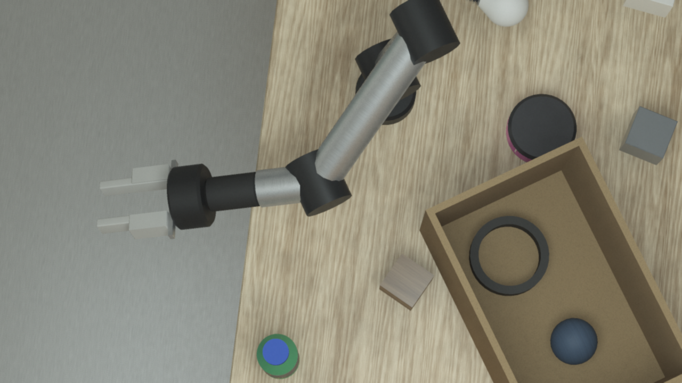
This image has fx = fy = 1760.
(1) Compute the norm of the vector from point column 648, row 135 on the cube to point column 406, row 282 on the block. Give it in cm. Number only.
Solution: 35
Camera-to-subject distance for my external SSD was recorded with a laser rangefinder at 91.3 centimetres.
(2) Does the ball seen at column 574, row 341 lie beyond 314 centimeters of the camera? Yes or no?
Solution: no
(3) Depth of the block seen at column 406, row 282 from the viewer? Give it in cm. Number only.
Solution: 212
